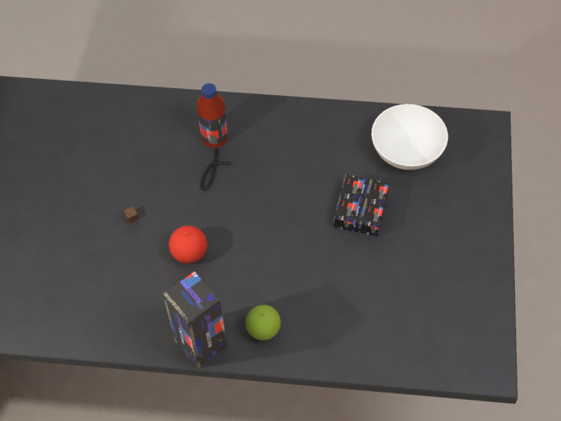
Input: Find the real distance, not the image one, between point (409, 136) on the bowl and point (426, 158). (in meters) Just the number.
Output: 0.07
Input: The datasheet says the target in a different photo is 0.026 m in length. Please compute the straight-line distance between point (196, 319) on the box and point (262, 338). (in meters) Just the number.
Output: 0.2
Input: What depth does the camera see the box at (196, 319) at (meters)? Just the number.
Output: 1.73
